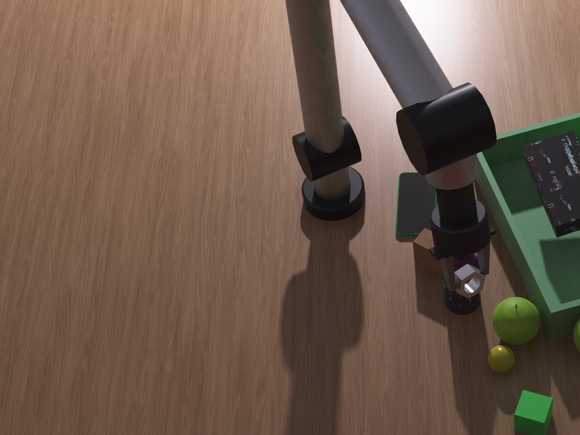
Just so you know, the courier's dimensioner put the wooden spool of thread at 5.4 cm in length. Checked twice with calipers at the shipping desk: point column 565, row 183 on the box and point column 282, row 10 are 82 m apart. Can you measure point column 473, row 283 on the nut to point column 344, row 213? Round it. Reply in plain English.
About 59 cm.
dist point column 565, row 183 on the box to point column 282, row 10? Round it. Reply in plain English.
About 82 cm, going by the photo. Is 82 m a typo?
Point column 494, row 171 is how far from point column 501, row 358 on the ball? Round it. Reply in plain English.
Around 43 cm.
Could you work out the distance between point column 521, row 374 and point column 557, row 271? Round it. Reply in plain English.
Around 22 cm.
